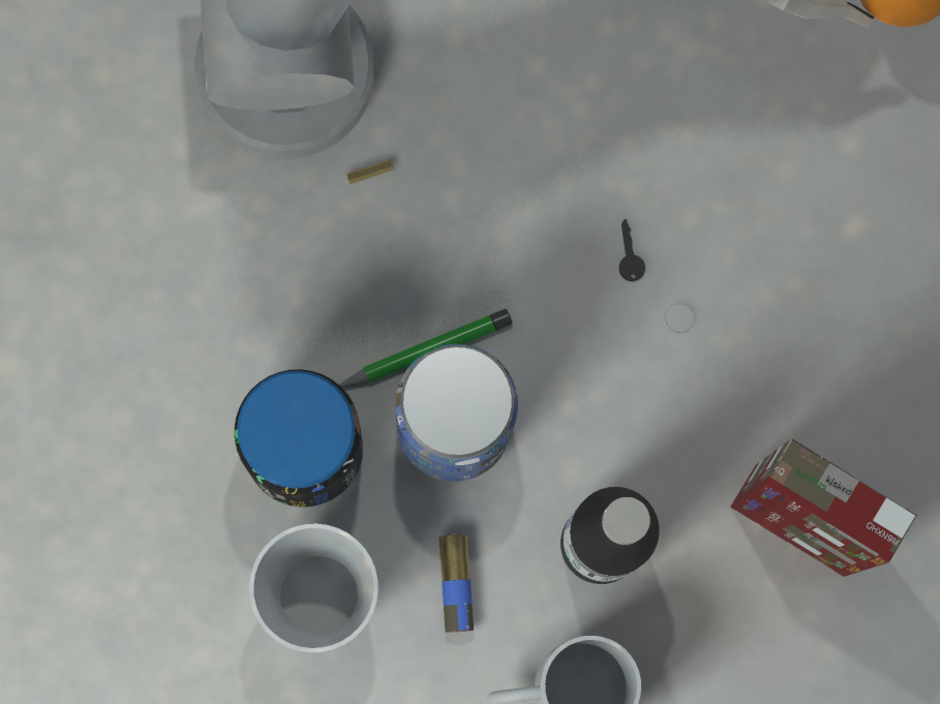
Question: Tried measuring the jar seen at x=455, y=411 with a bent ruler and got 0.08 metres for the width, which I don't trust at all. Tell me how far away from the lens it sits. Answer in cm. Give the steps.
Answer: Real span ≈ 8.3 cm
Opposite edges: (396, 412), (517, 412)
Span in the image = 517 − 396 = 121 px
Focal length ≈ 2590 px
Distance = focal length × real span ÷ span in the image = 2590 × 8.3 ÷ 121 = 177.7 cm
